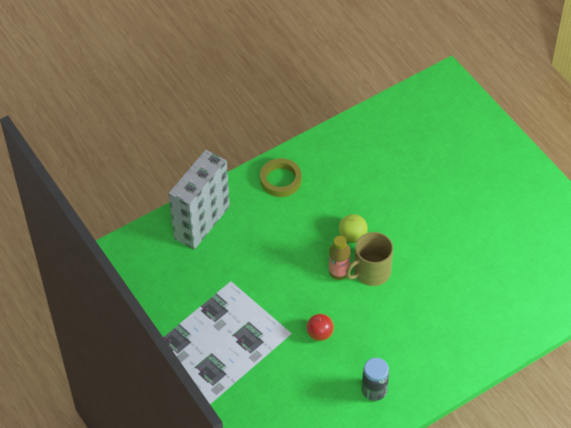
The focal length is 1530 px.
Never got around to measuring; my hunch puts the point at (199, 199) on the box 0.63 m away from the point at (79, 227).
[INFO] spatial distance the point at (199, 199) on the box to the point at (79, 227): 0.59 m.
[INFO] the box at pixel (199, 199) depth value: 3.67 m.
